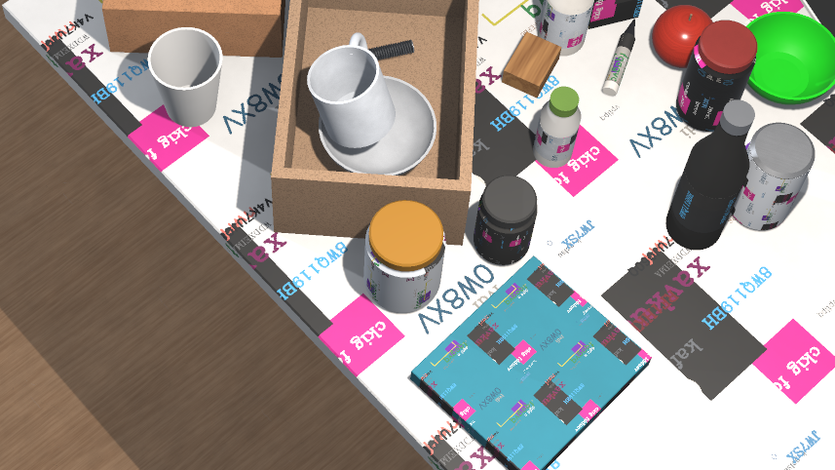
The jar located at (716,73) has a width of 6 cm.
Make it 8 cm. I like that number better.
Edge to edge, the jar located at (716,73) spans 6 cm.
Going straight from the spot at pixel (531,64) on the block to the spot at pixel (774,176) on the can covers 31 cm.
